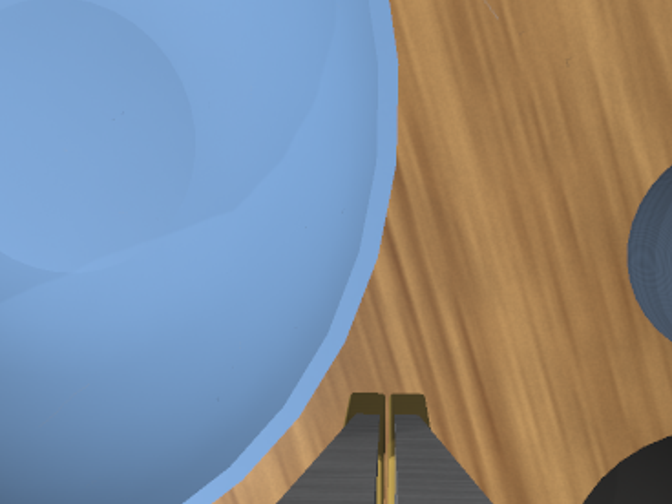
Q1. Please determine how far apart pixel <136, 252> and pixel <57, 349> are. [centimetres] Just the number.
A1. 3

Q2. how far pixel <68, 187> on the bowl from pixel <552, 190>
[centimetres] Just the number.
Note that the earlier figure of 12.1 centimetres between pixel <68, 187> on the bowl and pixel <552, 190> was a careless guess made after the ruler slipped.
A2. 12

